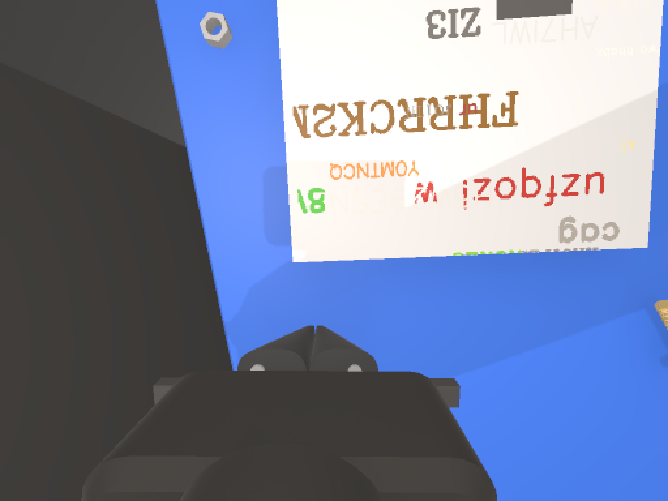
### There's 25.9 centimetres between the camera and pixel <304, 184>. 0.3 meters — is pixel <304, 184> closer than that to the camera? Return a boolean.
true

